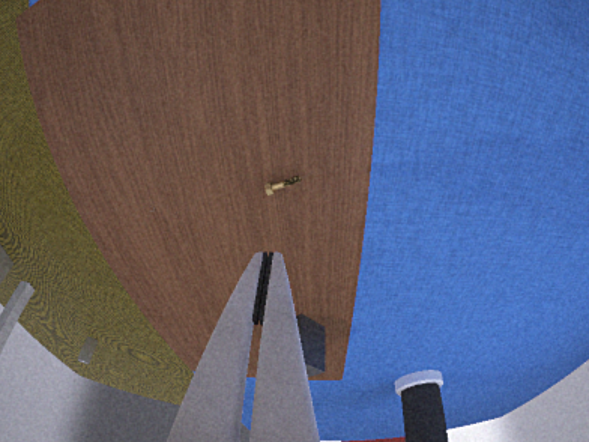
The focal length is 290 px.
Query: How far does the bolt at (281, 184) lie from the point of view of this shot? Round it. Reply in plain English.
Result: Maybe 20 cm.
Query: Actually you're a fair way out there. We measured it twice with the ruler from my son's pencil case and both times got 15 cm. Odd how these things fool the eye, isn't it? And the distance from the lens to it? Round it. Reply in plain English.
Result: No need to estimate: it's 15 cm.
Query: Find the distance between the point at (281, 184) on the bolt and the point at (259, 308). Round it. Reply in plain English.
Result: 8 cm
